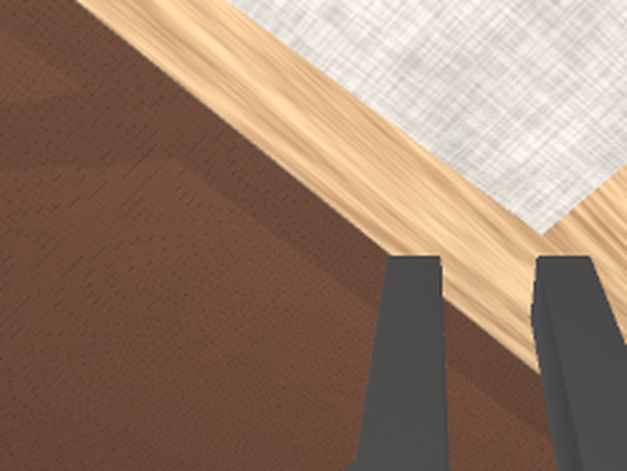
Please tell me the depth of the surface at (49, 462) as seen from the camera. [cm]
166.3 cm
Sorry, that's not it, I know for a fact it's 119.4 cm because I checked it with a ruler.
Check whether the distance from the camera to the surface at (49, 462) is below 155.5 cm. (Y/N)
Y
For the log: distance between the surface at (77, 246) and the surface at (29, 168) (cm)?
11.1 cm
